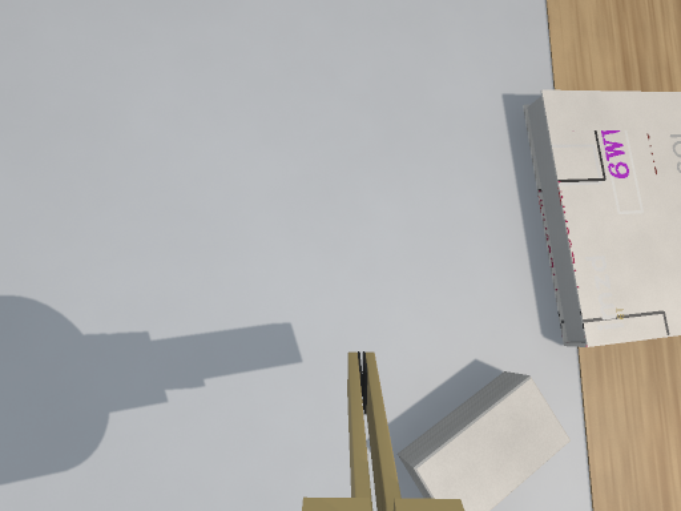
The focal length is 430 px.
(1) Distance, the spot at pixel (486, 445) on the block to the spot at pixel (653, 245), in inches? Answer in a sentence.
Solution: The vector from the spot at pixel (486, 445) on the block to the spot at pixel (653, 245) has a length of 5.5 inches.
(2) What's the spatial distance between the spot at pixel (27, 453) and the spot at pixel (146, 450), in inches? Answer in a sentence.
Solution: Measured in 3D, the distance from the spot at pixel (27, 453) to the spot at pixel (146, 450) is 1.8 inches.
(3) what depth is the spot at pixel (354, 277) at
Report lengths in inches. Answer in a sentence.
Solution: Measured from the camera, the spot at pixel (354, 277) is 8.3 inches away.
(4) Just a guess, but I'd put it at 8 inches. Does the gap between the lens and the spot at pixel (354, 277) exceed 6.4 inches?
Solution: Yes
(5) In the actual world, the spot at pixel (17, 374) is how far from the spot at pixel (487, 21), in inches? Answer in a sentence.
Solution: Between the spot at pixel (17, 374) and the spot at pixel (487, 21), the distance is 11.5 inches.
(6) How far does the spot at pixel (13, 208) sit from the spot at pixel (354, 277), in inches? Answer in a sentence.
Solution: Measured point to point, the spot at pixel (354, 277) and the spot at pixel (13, 208) are 6 inches apart.
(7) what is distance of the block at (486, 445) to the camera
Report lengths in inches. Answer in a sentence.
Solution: The camera is separated from the block at (486, 445) by 7.3 inches.
